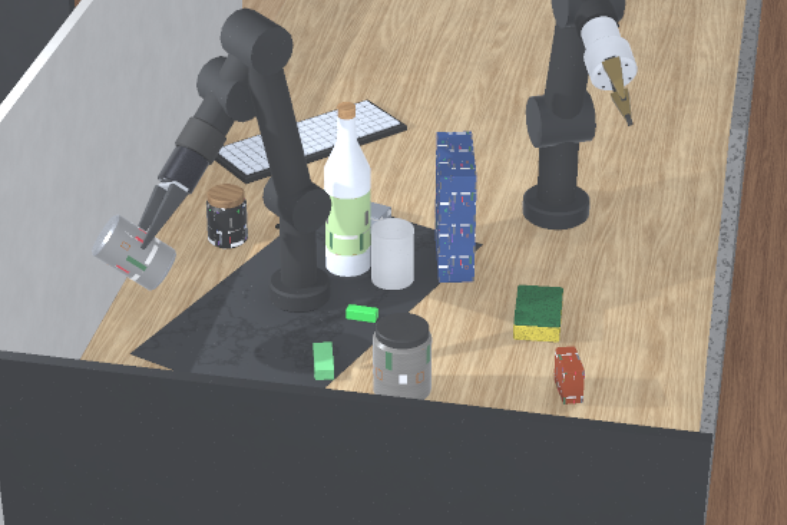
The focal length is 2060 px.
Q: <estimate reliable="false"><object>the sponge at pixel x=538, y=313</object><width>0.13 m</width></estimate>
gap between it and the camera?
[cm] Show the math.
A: Real span ≈ 7.3 cm
Edge pixels: (515, 311), (561, 315)
Span in pixels = √((561 - 515)² + (315 - 311)²) = 46 px
Depth = focal length · real span / span in pixels = 2060 · 7.3 / 46 = 326.9 cm
